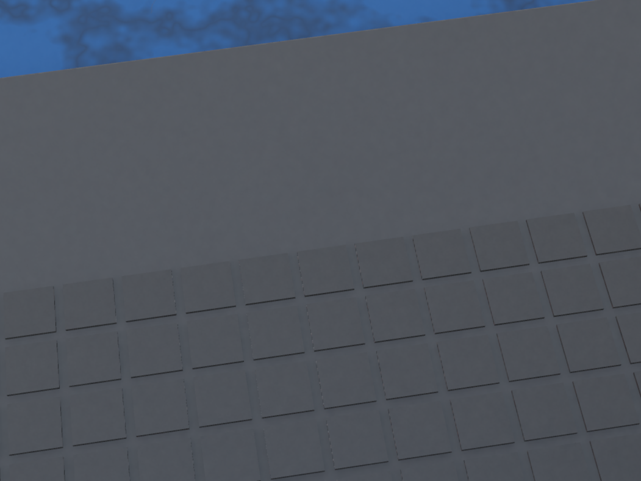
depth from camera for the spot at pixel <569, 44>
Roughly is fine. 41 cm
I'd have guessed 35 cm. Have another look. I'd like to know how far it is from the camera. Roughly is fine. 41 cm
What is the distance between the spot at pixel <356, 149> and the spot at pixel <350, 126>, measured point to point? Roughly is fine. 1 cm
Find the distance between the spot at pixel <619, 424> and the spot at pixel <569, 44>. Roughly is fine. 14 cm
